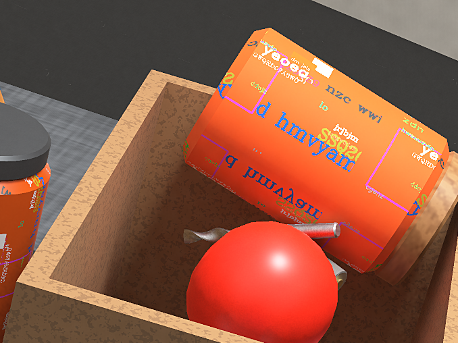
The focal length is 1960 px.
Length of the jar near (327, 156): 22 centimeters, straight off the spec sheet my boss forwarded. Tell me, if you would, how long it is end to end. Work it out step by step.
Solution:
True size = 22.0 cm (as stated)
There's nothing to calculate: the length is 22.0 cm.
